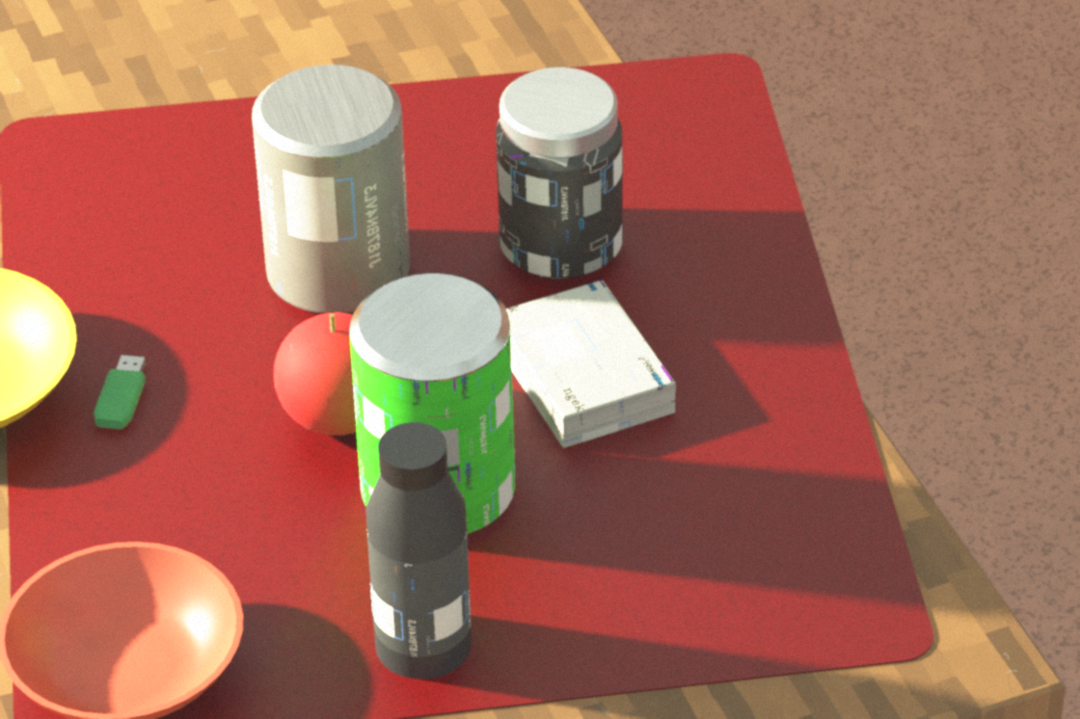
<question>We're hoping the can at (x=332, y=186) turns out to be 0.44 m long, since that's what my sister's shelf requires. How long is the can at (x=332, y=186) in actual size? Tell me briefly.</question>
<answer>0.13 m, roughly.</answer>
